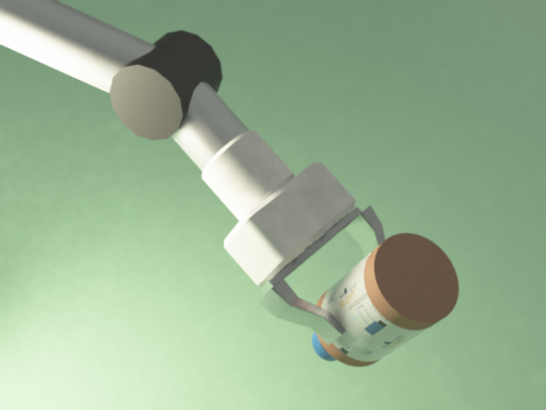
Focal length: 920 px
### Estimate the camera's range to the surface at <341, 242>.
46.2 inches.

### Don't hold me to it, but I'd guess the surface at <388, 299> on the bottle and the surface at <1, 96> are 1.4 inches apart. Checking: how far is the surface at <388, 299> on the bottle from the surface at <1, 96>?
35.9 inches.

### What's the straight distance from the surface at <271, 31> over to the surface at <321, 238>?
39.1 inches.

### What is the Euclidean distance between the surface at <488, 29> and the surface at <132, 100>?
46.7 inches.

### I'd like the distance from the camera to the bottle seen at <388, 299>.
24.1 inches.

